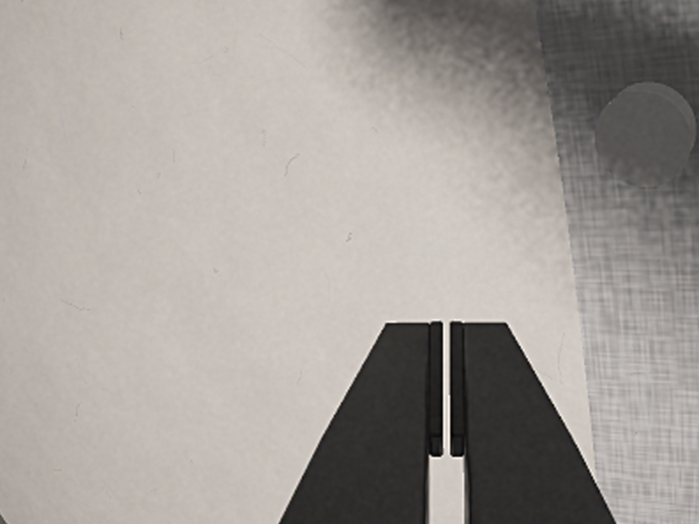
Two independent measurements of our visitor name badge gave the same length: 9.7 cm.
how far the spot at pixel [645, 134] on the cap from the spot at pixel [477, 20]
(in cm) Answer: 6.7 cm.
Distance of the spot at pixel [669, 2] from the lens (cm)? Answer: 17.7 cm.
